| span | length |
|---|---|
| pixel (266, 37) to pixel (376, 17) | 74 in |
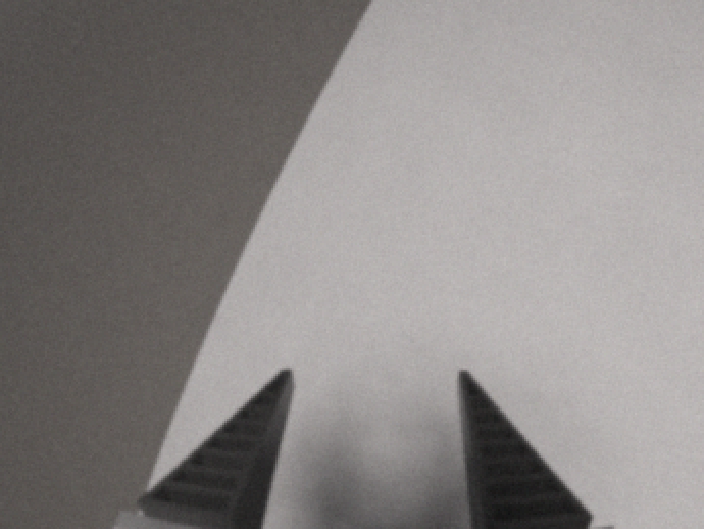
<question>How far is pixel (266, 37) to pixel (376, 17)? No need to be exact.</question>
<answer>74 in.</answer>
